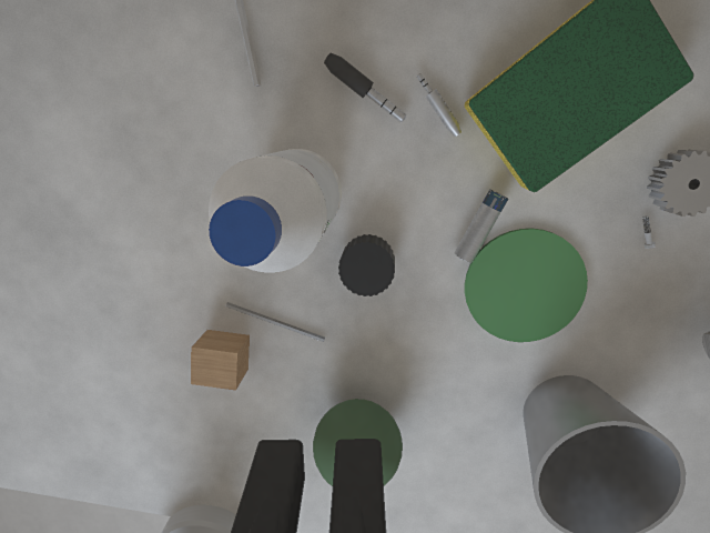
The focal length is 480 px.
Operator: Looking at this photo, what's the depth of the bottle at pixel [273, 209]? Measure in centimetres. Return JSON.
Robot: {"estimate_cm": 21.7}
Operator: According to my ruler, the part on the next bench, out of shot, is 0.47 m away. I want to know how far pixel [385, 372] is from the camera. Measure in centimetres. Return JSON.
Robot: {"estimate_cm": 37.3}
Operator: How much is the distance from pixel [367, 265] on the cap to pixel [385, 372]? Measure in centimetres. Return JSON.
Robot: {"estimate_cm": 9.8}
